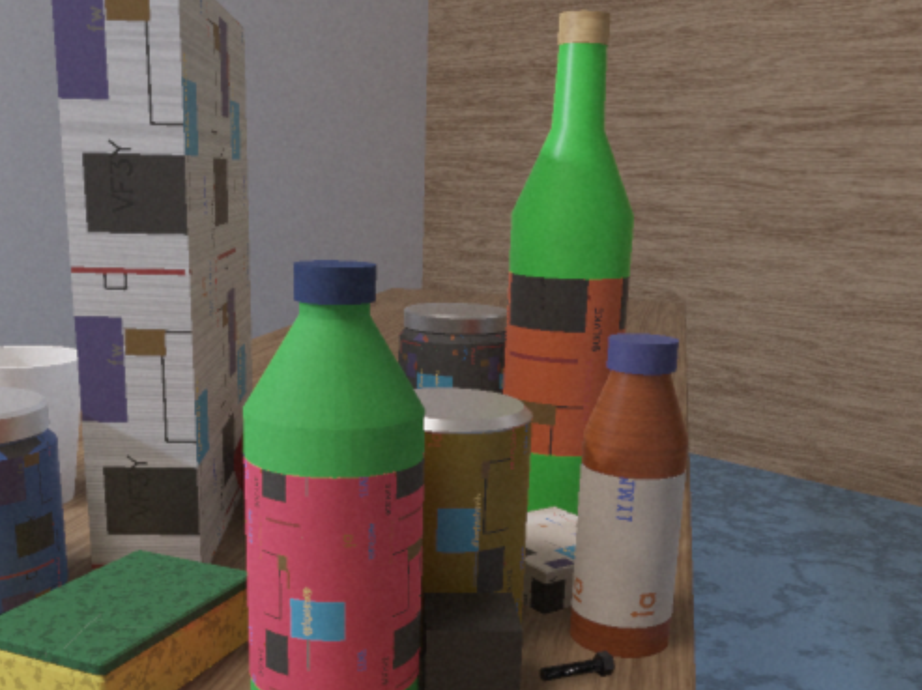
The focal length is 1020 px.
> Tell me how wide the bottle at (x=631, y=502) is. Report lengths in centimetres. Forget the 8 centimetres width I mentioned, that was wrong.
Around 4.4 centimetres.
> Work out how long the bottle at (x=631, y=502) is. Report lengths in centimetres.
Around 14.4 centimetres.
